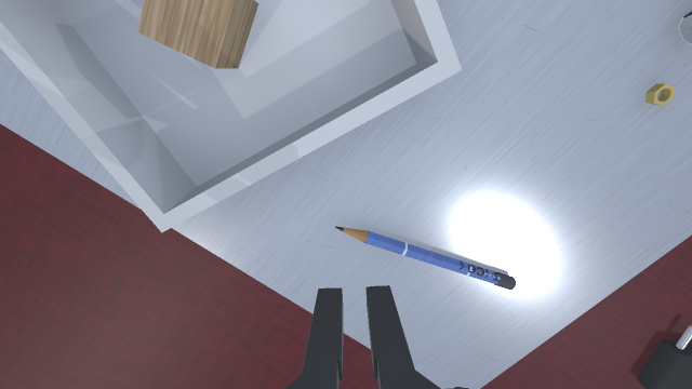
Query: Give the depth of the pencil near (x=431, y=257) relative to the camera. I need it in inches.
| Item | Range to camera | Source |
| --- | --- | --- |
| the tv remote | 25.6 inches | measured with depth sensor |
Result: Approximately 7.4 inches.
